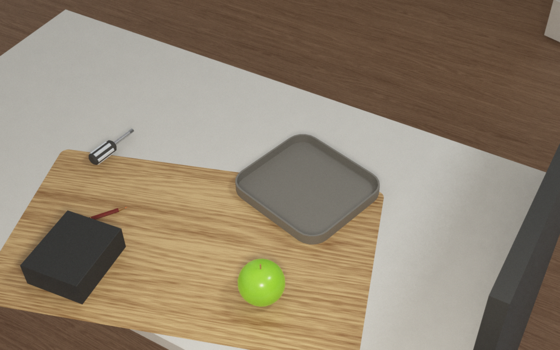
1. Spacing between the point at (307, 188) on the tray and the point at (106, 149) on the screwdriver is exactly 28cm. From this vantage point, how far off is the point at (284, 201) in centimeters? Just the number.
97.6
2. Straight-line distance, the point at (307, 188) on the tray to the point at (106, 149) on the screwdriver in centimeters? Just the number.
28
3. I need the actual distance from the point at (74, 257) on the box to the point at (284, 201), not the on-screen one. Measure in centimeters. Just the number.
27
